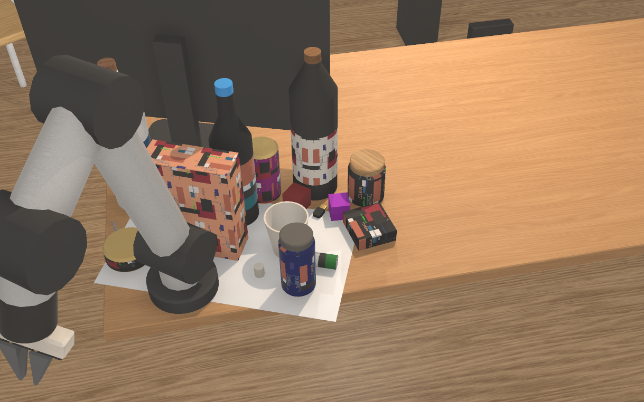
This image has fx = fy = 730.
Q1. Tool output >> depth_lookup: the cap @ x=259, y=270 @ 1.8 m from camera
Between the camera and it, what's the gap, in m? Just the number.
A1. 1.8

